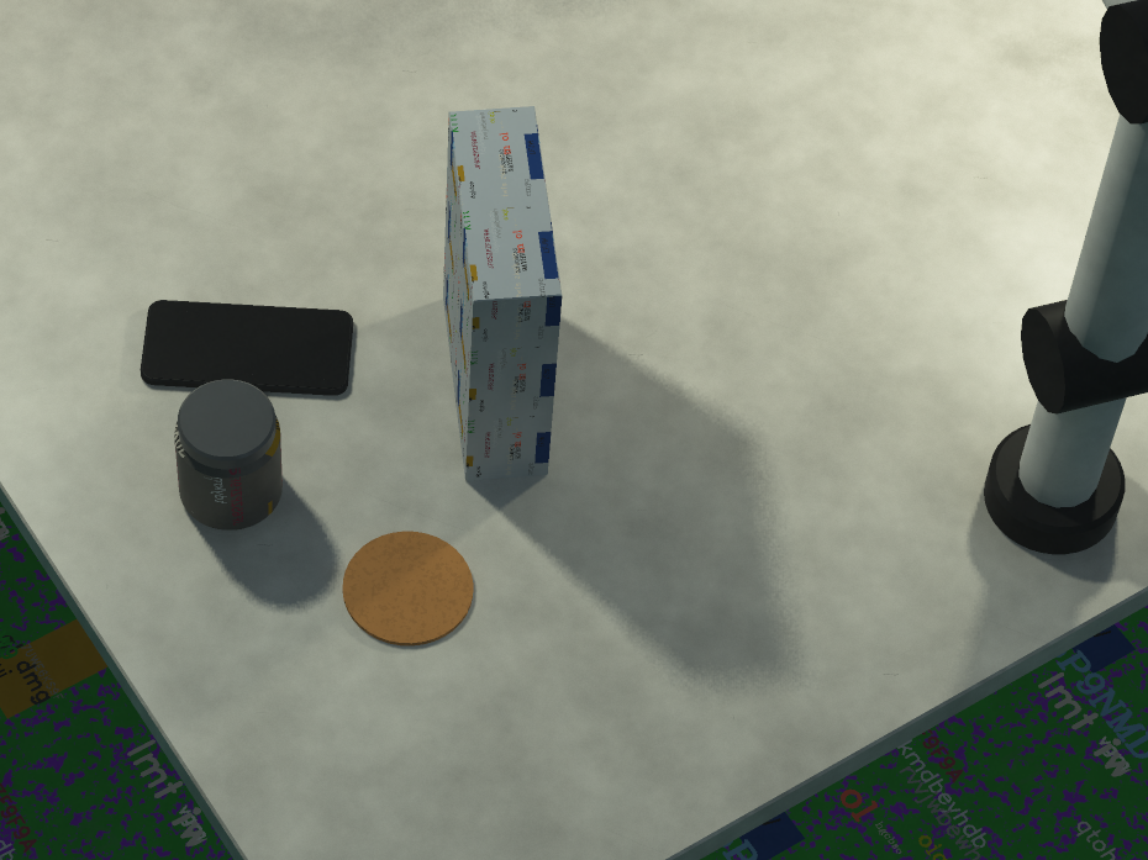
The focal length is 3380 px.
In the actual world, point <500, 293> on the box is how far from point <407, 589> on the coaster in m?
0.25
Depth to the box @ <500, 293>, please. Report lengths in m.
2.29
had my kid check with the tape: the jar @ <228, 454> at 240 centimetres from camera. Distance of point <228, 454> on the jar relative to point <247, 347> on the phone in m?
0.18
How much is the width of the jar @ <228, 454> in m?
0.07
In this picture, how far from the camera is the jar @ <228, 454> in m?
2.4
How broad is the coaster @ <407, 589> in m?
0.09
